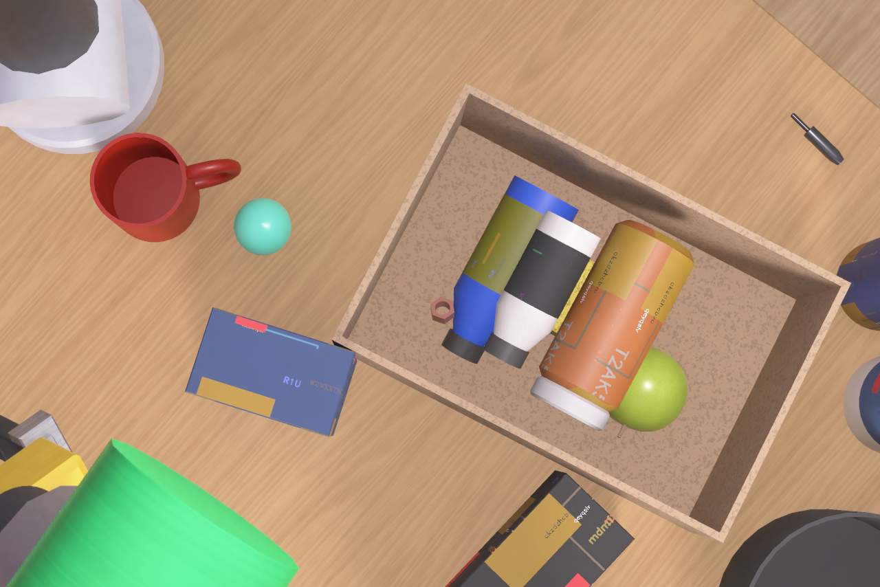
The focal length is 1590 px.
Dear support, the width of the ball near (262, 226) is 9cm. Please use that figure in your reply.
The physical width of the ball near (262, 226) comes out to 9cm.
